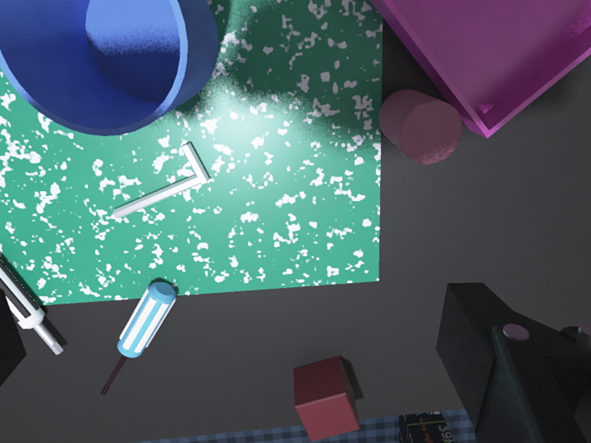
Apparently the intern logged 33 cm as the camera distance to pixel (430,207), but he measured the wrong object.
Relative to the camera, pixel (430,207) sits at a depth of 29.8 cm.
